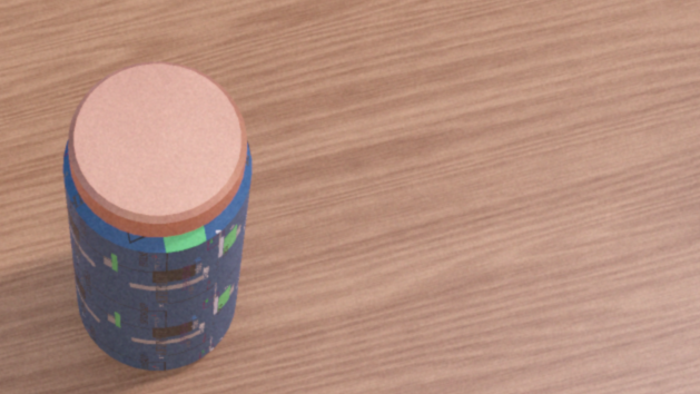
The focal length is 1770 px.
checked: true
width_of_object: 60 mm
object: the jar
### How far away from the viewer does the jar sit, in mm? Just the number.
569

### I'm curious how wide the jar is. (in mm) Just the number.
60

